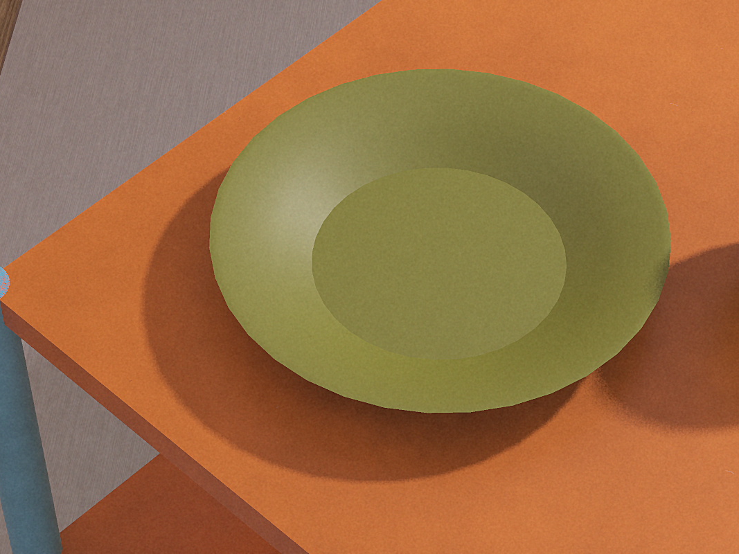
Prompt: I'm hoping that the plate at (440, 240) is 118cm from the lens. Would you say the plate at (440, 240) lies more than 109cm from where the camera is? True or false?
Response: False

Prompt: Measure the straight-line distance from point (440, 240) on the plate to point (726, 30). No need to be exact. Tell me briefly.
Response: Roughly 16cm.

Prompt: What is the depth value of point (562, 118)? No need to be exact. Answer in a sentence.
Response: Point (562, 118) sits about 79cm away.

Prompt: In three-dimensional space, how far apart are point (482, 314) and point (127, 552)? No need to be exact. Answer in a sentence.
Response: It comes to 22cm.

